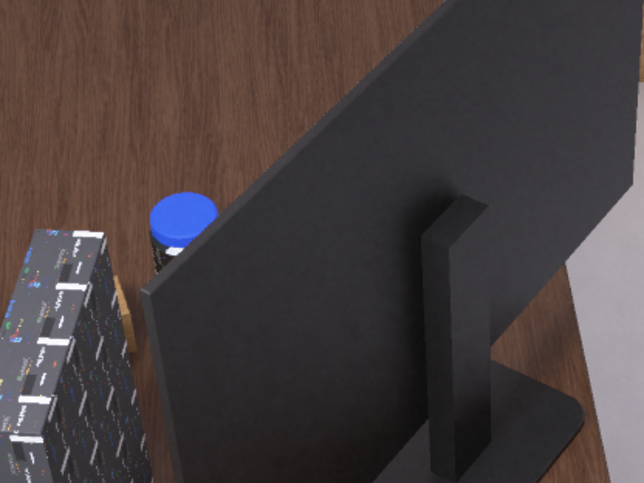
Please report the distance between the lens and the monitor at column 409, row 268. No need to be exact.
1.5 m
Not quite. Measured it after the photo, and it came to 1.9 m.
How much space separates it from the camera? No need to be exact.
1.9 m
